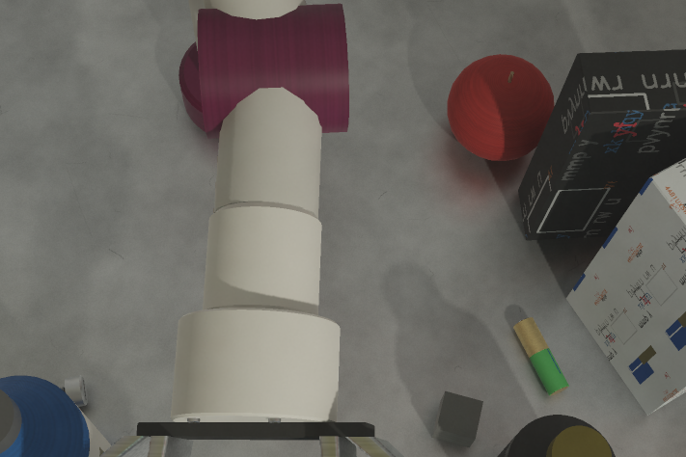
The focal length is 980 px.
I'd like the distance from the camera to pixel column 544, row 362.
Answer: Estimated at 62.4 cm.
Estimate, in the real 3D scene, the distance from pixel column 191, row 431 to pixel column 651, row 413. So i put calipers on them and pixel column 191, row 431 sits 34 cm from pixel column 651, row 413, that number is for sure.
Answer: From what you told me, 34 cm.
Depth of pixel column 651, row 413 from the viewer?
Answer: That's 61.9 cm.
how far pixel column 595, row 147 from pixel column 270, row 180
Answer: Straight line: 22.4 cm.
